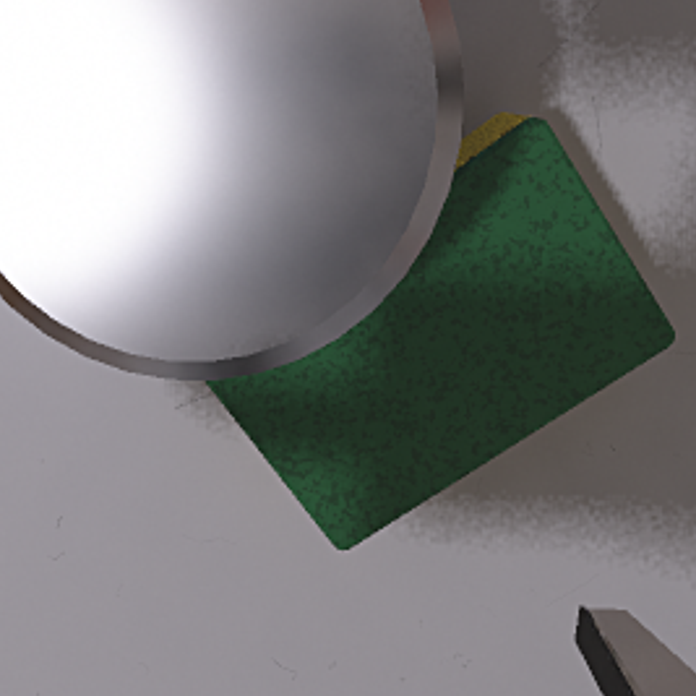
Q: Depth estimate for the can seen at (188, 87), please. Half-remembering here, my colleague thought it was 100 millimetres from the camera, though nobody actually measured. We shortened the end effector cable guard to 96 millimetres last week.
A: Around 129 millimetres
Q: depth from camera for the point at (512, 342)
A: Around 216 millimetres
